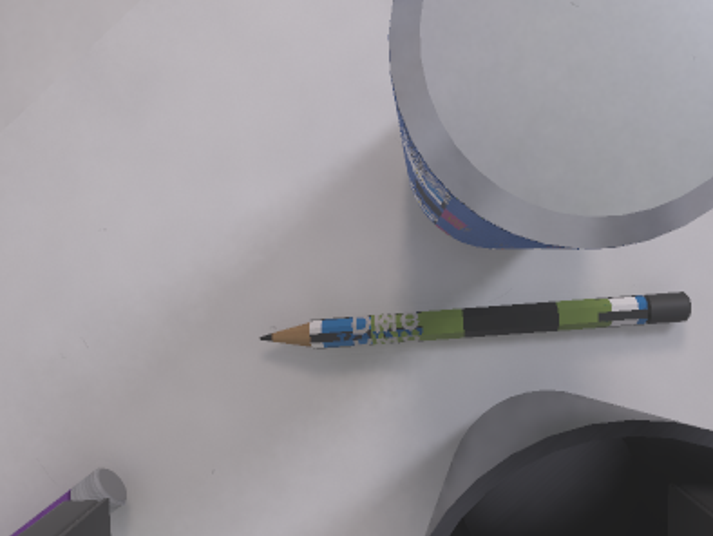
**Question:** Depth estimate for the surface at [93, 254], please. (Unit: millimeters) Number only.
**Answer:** 238

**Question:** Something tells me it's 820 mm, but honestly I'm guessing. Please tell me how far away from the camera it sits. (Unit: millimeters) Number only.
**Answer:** 238

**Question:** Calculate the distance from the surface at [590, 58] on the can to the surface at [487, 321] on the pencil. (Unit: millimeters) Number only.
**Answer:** 133

